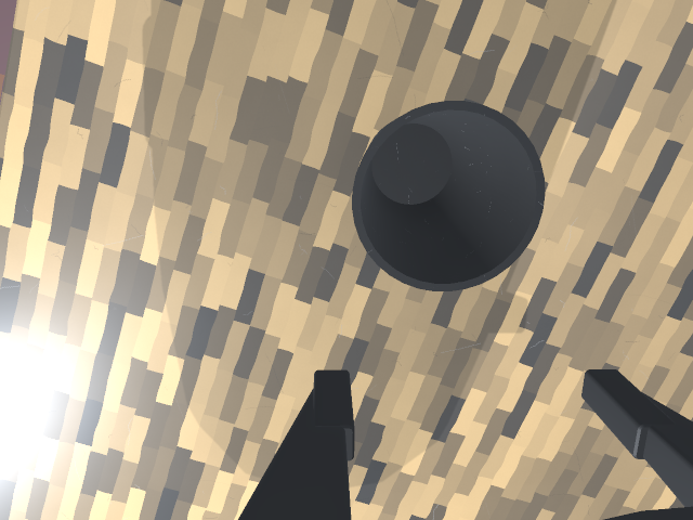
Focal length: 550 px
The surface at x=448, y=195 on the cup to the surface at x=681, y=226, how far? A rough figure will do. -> 13 cm.
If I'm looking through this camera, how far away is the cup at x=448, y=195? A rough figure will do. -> 27 cm.
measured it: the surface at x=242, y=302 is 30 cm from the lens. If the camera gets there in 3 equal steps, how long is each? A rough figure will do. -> 10 cm.
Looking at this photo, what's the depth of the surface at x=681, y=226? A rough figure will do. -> 29 cm.
